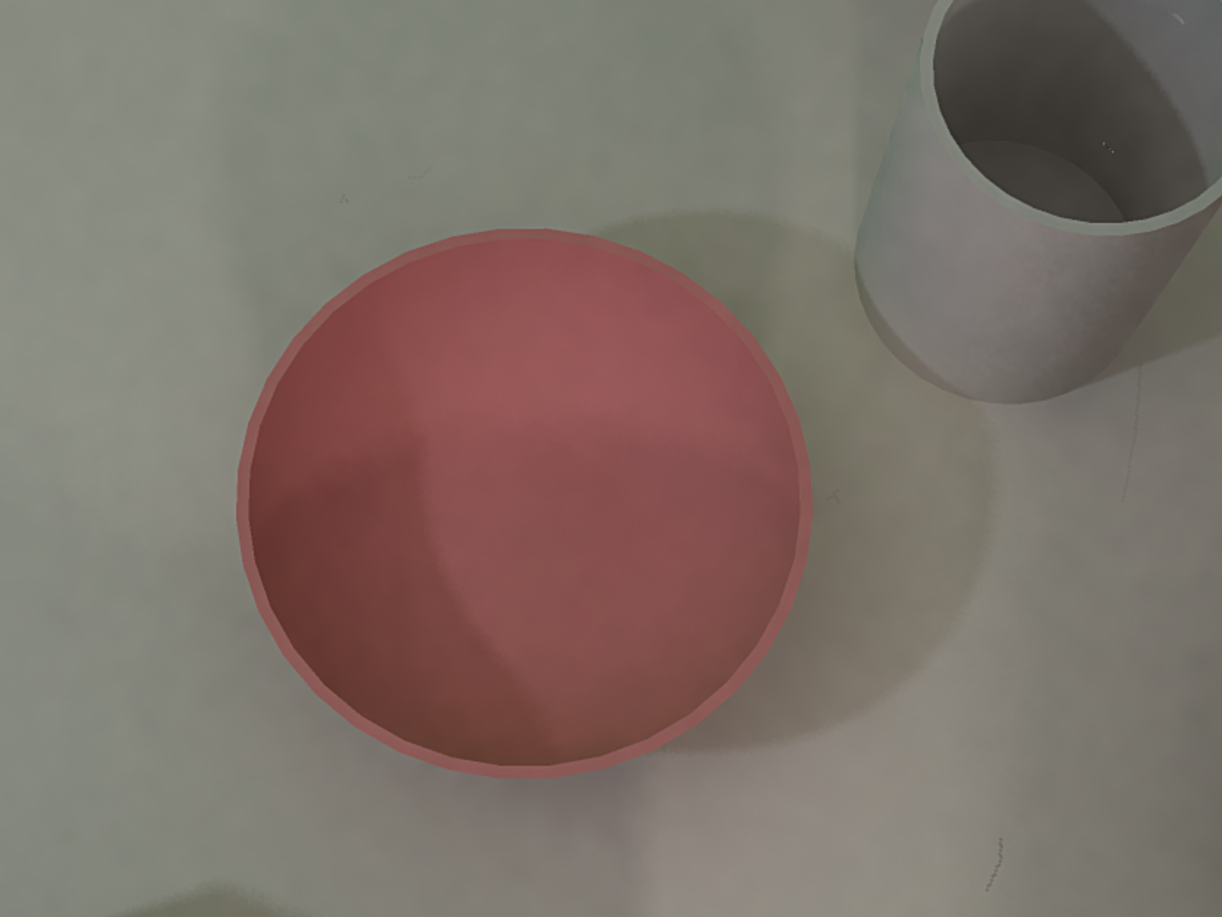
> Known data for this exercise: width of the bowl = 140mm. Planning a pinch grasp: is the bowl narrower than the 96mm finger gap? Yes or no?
No.
